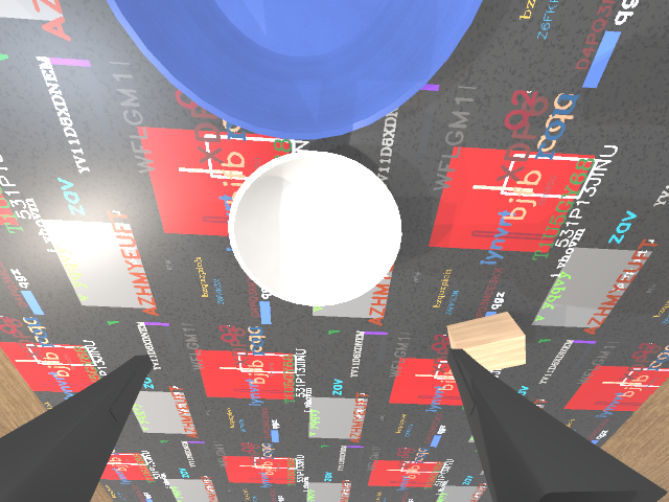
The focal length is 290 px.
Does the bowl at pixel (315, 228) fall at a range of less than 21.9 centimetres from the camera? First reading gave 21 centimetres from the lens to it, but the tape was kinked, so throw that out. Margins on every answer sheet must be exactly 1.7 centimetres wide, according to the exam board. Yes.
